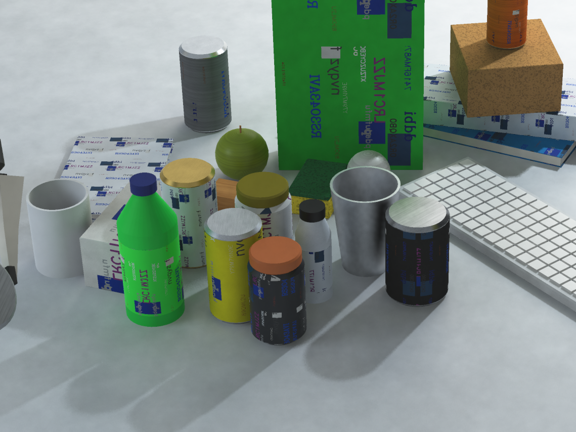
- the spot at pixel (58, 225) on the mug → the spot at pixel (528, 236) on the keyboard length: 0.6 metres
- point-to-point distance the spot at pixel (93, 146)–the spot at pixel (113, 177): 0.1 metres
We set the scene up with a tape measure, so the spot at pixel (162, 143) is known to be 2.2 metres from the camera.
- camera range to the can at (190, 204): 1.9 metres
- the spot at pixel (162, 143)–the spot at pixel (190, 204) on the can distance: 0.3 metres
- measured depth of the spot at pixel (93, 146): 2.2 metres
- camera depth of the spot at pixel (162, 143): 2.2 metres
